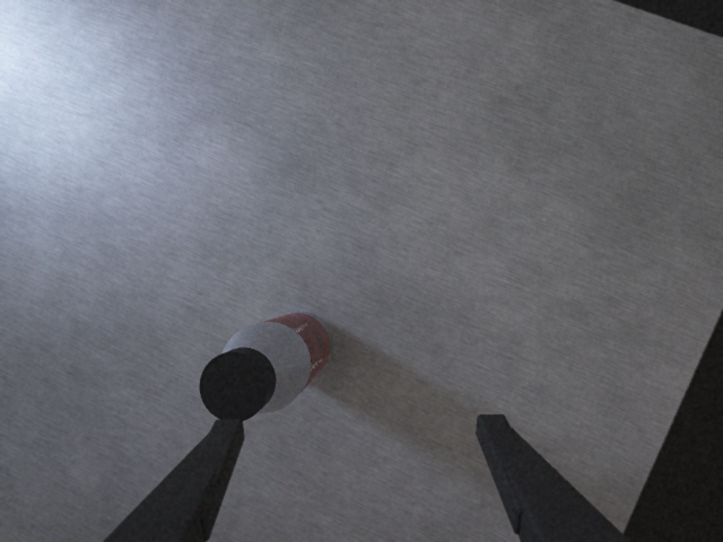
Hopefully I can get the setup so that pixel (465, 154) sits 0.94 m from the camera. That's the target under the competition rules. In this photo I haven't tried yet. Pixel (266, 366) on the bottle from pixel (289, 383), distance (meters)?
Straight line: 0.025 m.
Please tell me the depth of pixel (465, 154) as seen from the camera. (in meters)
Estimated at 0.308 m.
